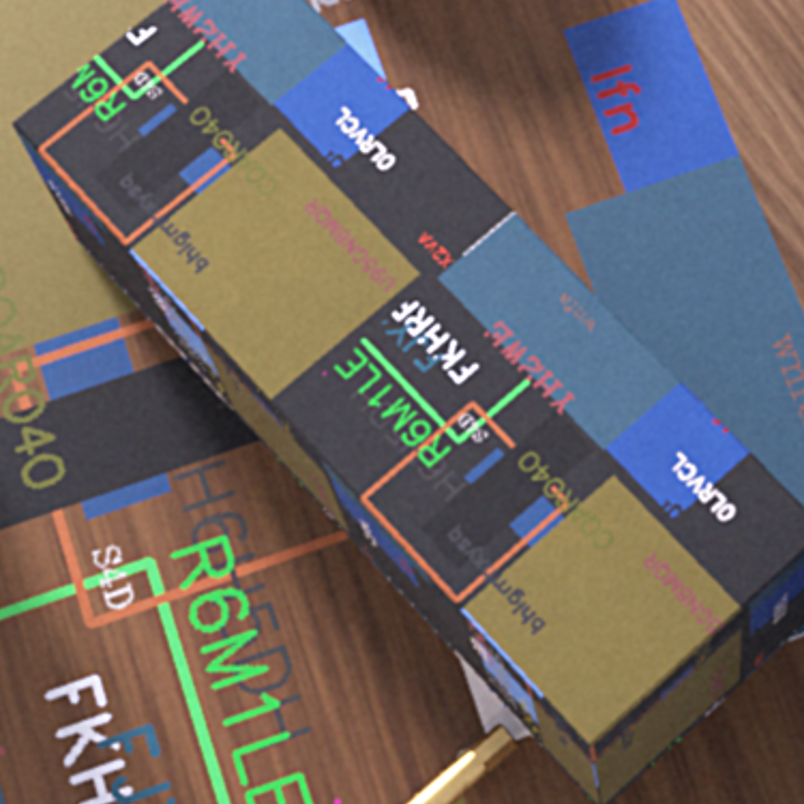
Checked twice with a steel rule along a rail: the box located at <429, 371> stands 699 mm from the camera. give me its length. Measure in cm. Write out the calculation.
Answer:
Depth = 69.9 cm (given)
Opposite edges: (128, 33), (733, 692)
Apparent size = √((733 - 128)² + (692 - 33)²) = 895 px
Focal length ≈ 2850 px
Actual size = depth × apparent size / focal length = 69.9 × 895 / 2850 = 22.0 cm
